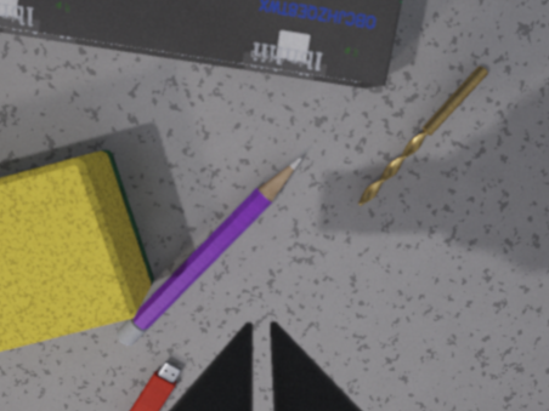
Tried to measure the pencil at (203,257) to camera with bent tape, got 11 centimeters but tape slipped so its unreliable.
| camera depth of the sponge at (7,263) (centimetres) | 17 |
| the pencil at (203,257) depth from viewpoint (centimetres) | 20 |
